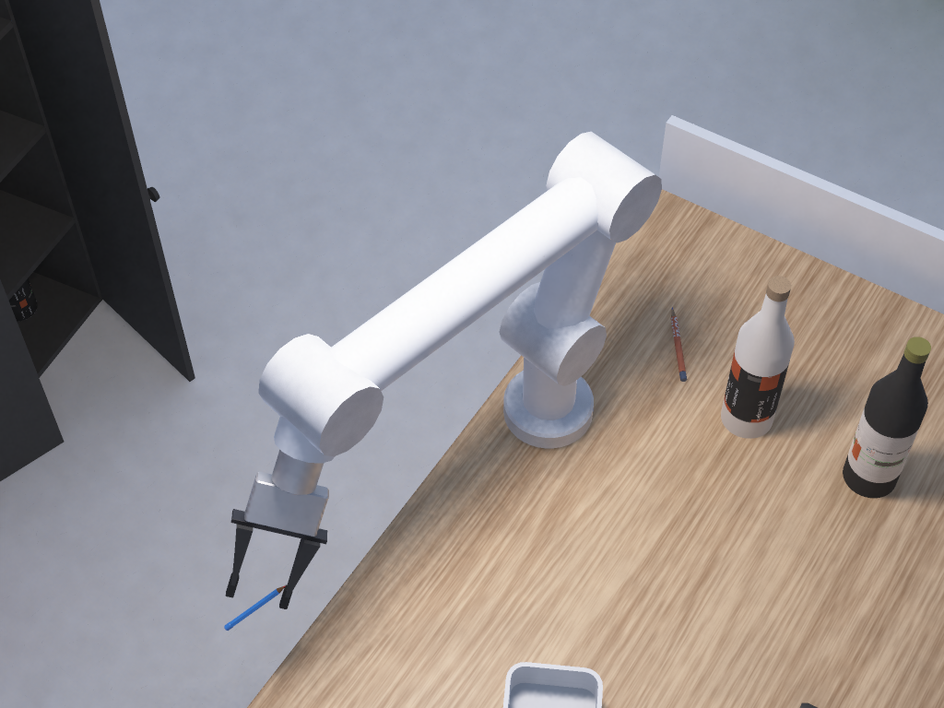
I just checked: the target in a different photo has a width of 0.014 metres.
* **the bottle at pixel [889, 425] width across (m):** 0.07
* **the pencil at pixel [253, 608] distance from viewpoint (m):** 1.87
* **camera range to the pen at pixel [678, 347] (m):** 2.26
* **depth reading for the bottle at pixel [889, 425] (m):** 1.98
